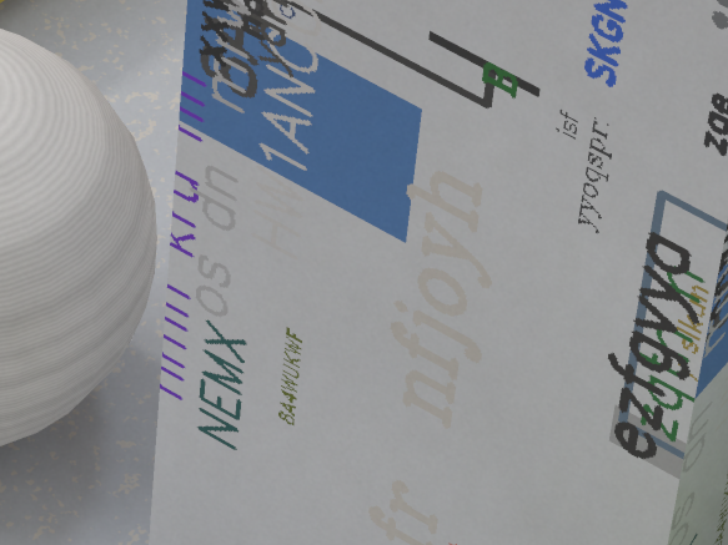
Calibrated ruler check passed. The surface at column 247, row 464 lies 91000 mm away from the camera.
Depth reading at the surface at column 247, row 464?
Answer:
Roughly 640 mm. The 91000 mm figure must have the wrong number or unit.
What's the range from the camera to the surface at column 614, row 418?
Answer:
around 593 mm
